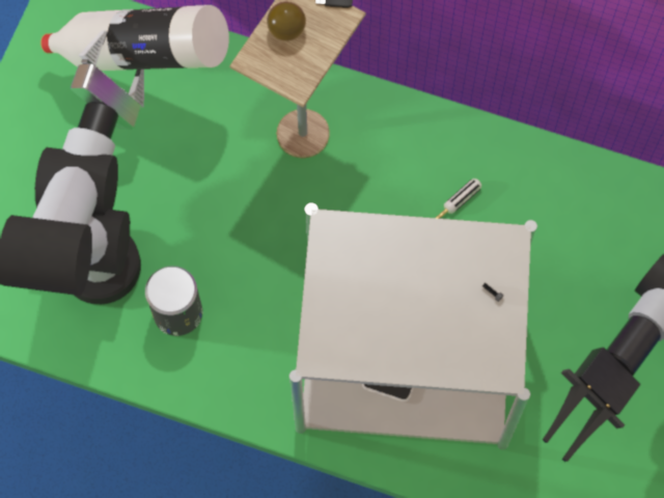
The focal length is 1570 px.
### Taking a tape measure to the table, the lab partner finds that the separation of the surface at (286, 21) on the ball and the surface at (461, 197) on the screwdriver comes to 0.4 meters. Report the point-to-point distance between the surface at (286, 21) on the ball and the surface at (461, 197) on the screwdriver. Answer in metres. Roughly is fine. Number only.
0.4

